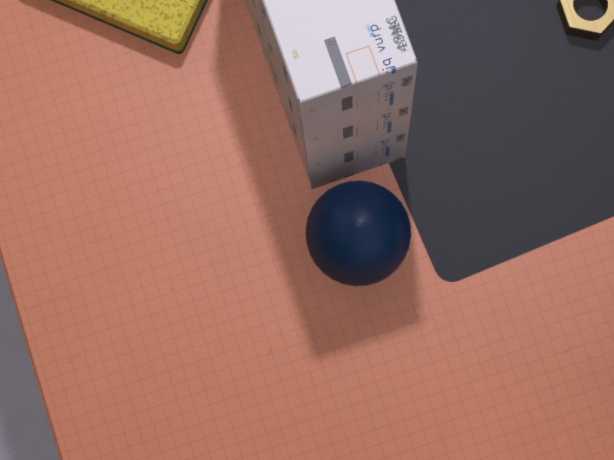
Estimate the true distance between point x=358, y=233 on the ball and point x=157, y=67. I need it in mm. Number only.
173
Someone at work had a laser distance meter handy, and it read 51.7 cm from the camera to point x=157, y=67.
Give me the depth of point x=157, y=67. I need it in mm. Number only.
517
